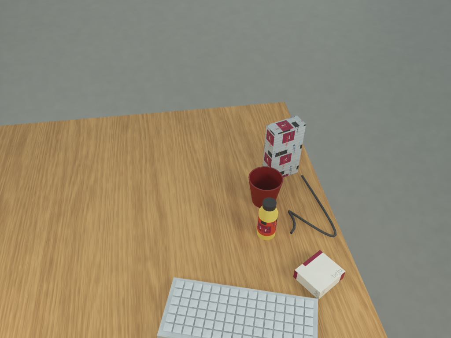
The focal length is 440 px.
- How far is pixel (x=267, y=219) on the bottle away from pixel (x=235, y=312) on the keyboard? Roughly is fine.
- The distance is about 21 cm.
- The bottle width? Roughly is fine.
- My estimate is 4 cm.
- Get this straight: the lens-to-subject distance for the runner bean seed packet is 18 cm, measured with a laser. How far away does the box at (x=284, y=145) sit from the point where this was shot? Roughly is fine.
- The camera is 108 cm from the box at (x=284, y=145).
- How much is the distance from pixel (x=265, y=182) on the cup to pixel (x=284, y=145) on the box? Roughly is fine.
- Roughly 11 cm.
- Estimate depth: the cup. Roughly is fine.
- 111 cm from the camera.
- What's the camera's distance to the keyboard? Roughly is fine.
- 87 cm or so.
